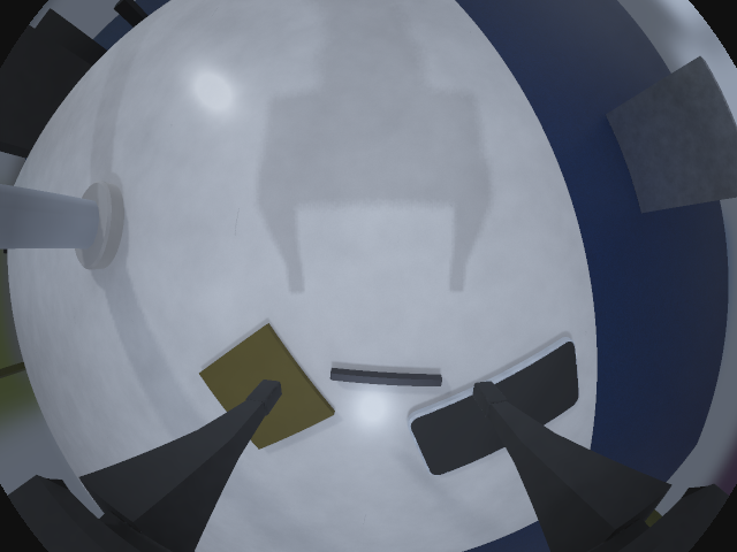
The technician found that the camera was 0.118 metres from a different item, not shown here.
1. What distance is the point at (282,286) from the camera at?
0.168 metres
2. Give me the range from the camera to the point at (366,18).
0.157 metres
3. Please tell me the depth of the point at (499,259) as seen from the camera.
0.164 metres
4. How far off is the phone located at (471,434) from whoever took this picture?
0.162 metres
